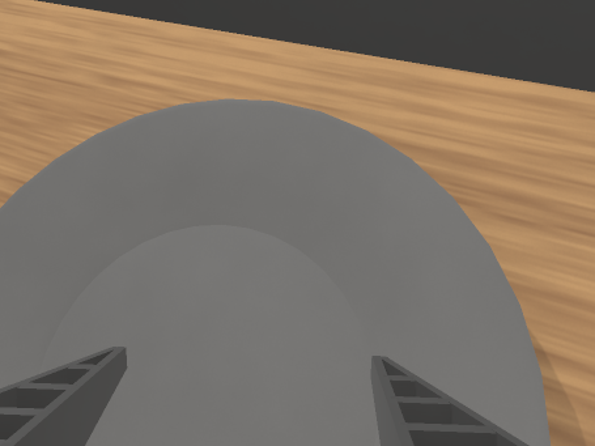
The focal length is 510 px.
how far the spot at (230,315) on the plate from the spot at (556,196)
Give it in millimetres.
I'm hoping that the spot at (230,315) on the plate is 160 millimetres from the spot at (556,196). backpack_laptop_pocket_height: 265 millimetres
141
